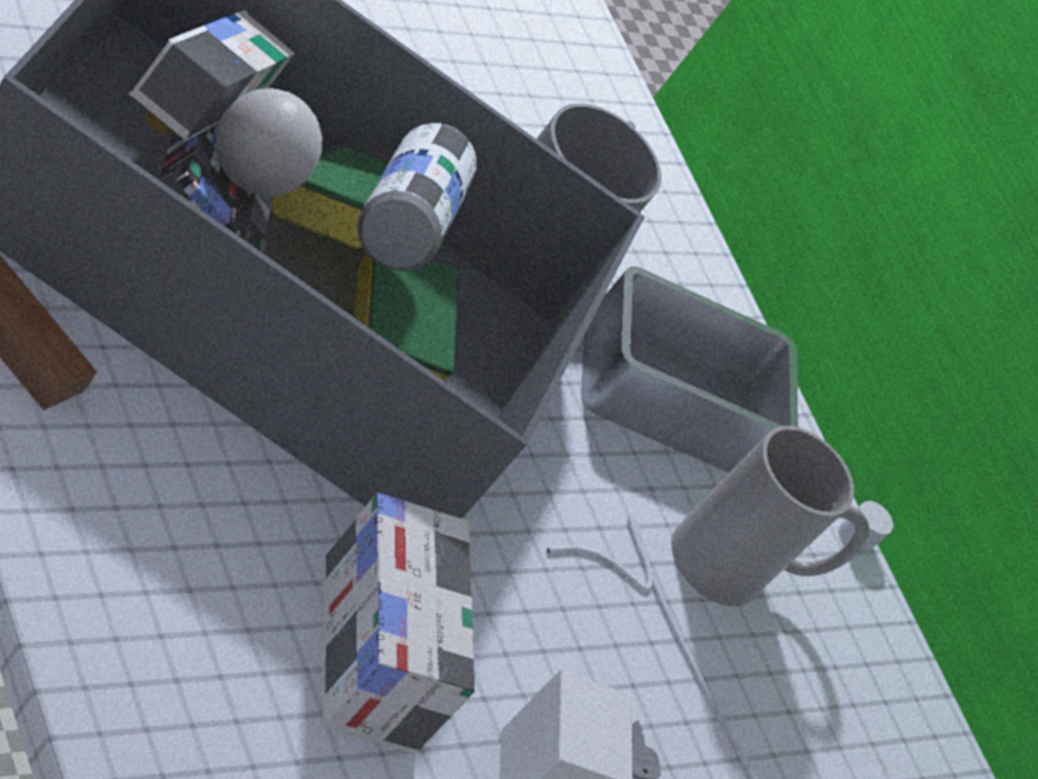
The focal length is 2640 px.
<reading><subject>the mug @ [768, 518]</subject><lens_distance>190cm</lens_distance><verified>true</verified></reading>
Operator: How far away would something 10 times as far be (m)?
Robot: 19 metres.
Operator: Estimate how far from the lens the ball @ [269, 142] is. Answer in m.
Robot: 1.81 metres.
